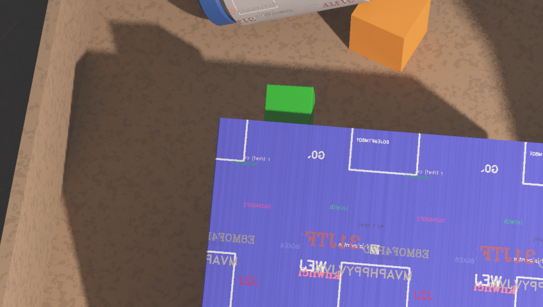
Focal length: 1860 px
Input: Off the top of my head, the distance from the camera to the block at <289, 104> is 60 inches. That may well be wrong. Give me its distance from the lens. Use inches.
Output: 44.8 inches
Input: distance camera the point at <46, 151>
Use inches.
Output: 45.2 inches
